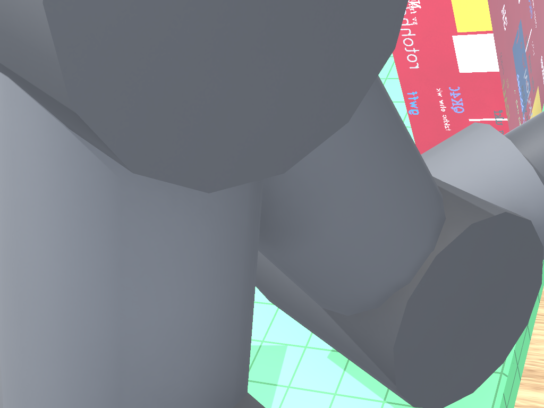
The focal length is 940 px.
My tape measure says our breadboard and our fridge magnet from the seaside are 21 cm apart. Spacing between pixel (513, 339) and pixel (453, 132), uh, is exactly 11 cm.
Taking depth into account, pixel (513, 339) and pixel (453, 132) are 11 cm apart.
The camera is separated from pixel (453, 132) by 41.8 cm.
